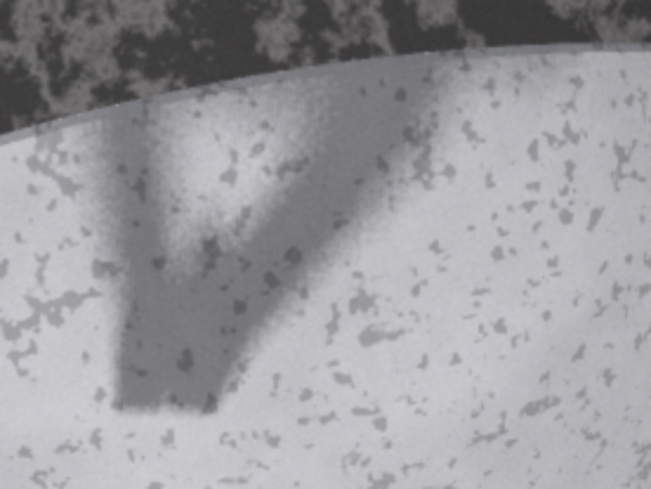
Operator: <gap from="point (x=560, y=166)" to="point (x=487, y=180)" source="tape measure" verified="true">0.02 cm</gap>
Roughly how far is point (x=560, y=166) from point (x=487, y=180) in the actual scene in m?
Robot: Roughly 0.02m. The 0.02 cm figure must have the wrong number or unit.
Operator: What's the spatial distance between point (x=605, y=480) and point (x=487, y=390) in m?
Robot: 0.068m
